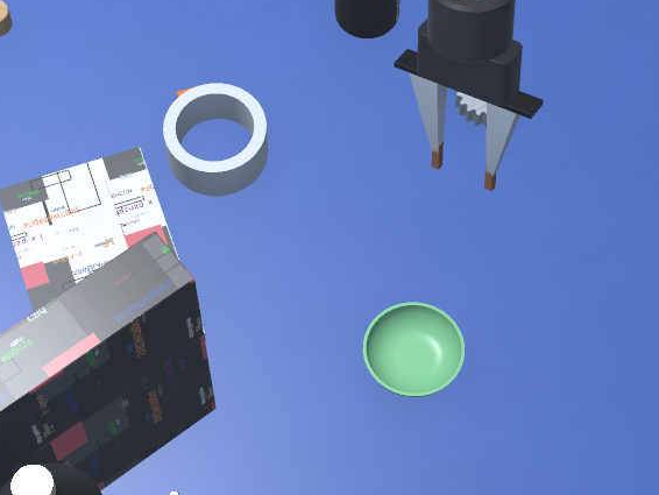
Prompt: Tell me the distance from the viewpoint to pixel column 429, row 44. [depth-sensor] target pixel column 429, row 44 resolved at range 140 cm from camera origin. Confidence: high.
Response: 140 cm

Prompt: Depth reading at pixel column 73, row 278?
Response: 157 cm

